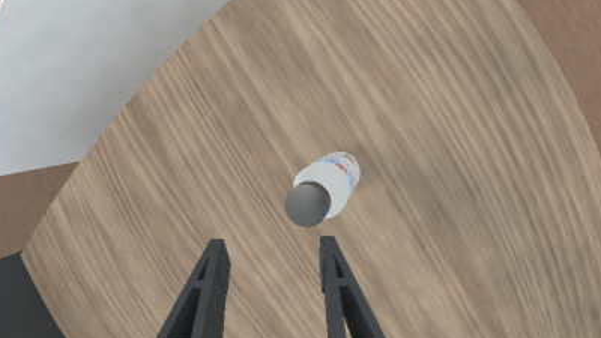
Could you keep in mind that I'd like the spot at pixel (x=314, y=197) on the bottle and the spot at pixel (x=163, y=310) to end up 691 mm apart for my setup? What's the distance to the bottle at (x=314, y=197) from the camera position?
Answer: The bottle at (x=314, y=197) sits about 211 mm away.
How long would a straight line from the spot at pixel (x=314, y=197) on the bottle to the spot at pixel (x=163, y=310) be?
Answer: The distance is about 407 mm.
